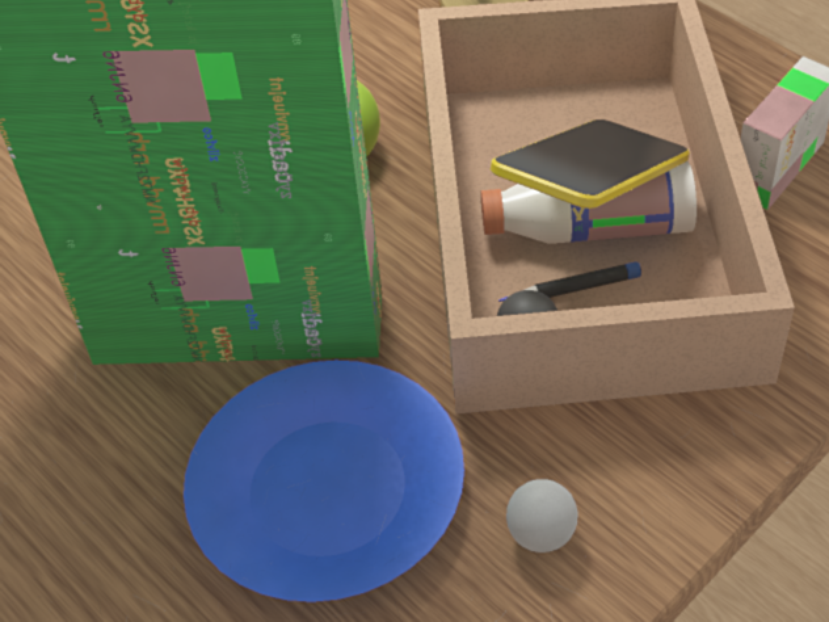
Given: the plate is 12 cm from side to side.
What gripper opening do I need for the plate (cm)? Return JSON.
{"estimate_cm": 12}
